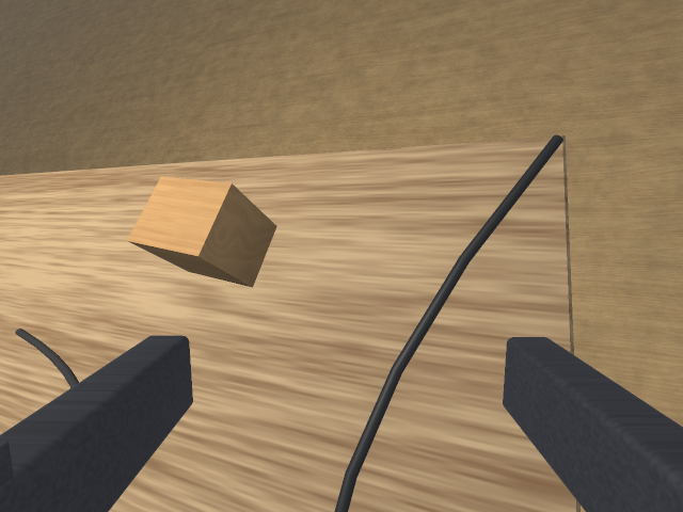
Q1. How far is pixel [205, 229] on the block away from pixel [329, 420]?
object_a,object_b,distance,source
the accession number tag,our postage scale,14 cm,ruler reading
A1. 13.5 cm.

